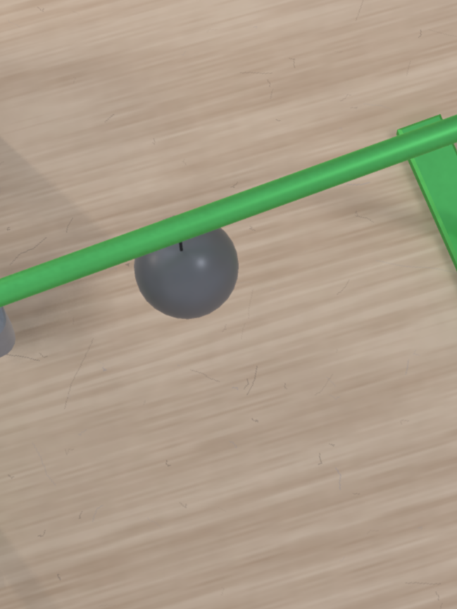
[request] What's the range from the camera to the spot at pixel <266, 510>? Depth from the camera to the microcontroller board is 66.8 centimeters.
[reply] 96.6 centimeters.
